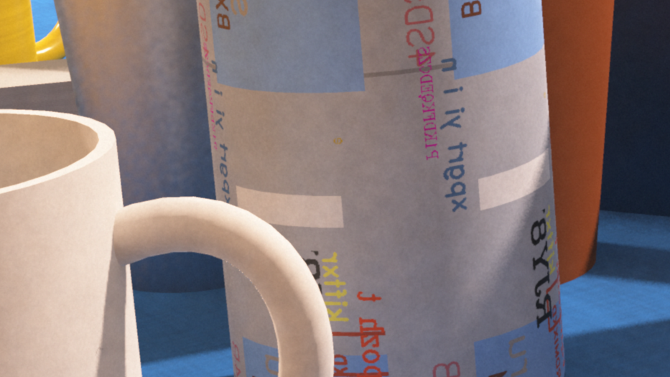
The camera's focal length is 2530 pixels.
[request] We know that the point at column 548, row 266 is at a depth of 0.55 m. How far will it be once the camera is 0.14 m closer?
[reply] 0.41 m
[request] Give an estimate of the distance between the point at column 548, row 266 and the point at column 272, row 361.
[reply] 0.06 m
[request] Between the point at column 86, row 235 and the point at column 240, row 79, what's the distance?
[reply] 0.09 m
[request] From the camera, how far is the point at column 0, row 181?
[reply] 0.5 m
